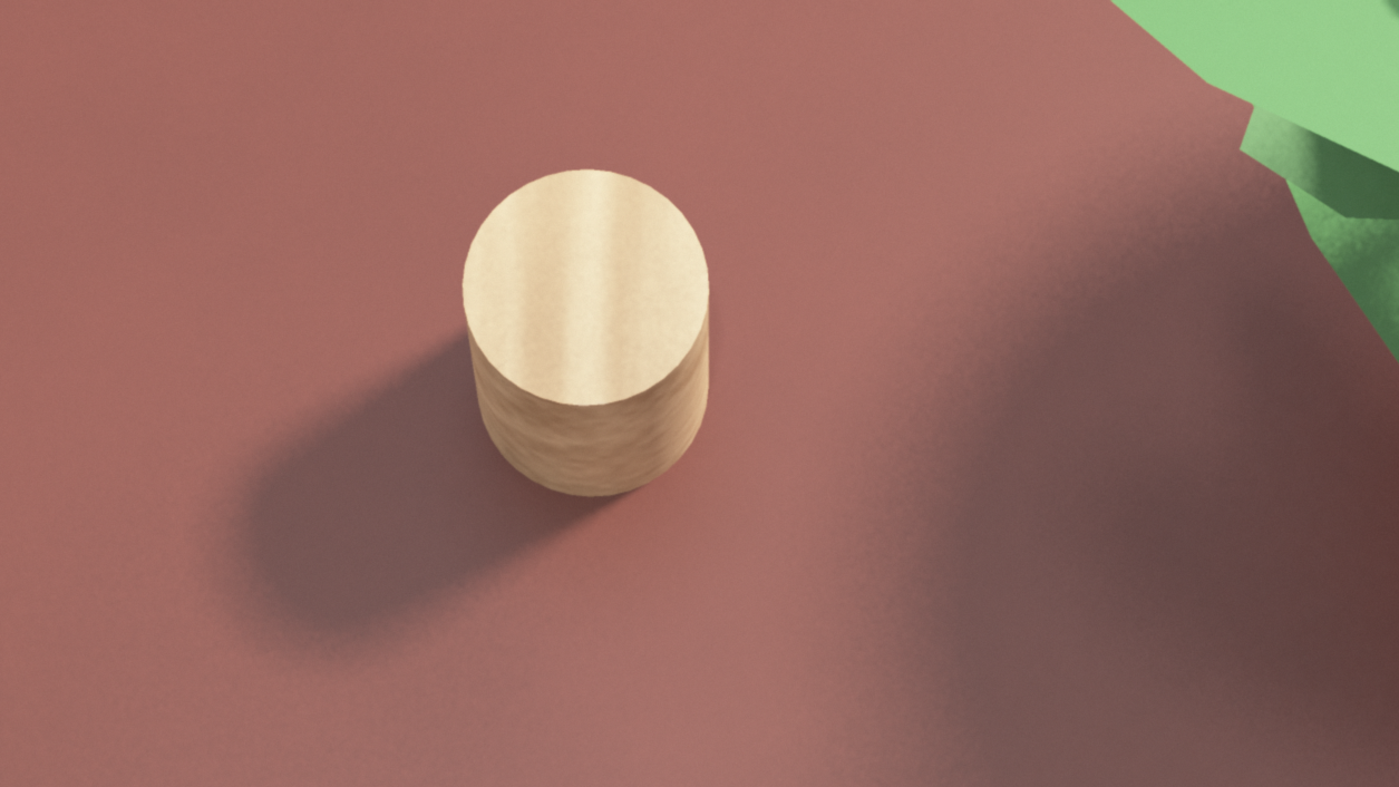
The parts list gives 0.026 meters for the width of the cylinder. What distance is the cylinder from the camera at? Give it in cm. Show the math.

Physical size ≈ 2.6 cm (from the question)
Edges: (468, 332), (708, 332)
Apparent size = 708 - 468 = 240 px
Focal length ≈ 5370 px
Depth = focal length · physical size / apparent size = 5370 · 2.6 / 240 = 58.2 cm
